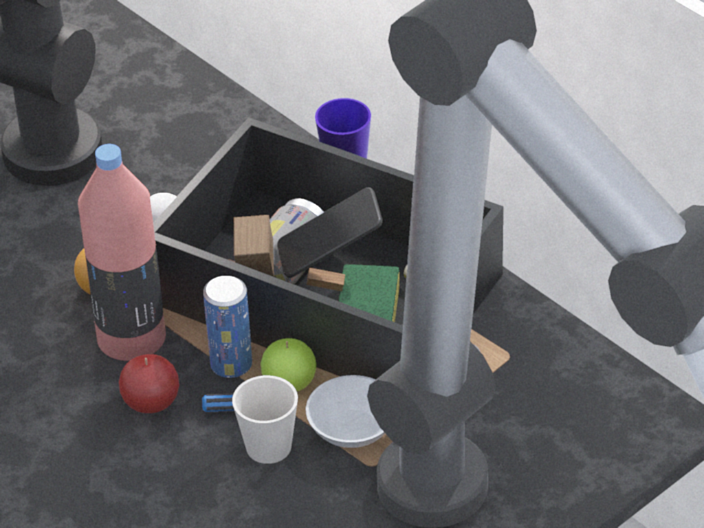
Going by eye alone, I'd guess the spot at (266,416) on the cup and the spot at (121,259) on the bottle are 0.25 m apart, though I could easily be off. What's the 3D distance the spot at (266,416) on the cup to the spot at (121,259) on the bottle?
It's about 0.26 m.
